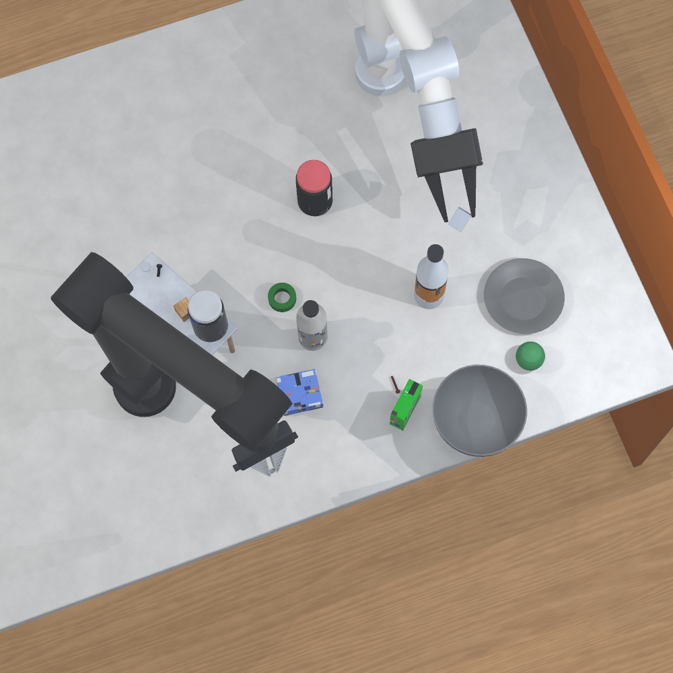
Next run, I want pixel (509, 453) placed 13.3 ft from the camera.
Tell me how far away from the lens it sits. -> 11.5 ft.
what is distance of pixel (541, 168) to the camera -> 9.6 ft.
